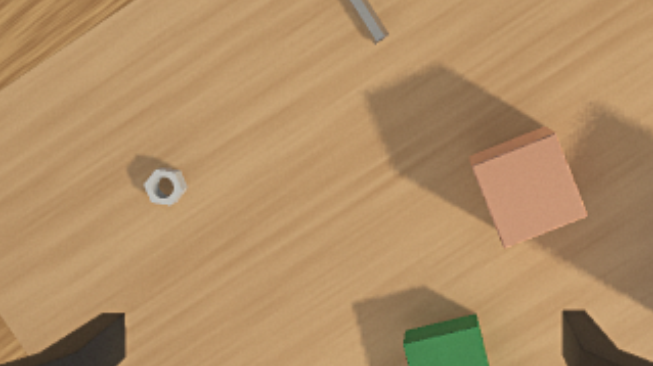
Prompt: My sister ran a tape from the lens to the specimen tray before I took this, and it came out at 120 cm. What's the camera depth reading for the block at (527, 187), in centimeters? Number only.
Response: 34.1

